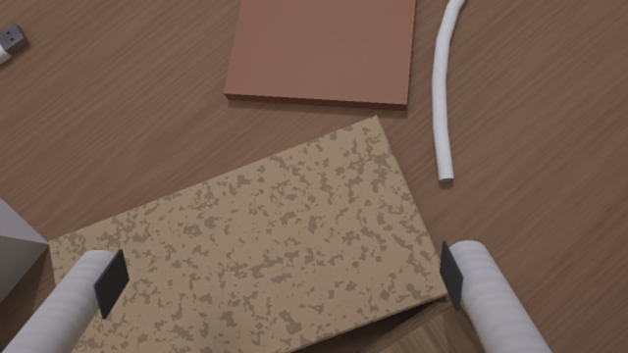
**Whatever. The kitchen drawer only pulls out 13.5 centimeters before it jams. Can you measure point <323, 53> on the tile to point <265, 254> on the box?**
9.7 centimeters

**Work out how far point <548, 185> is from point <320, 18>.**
12.6 centimeters

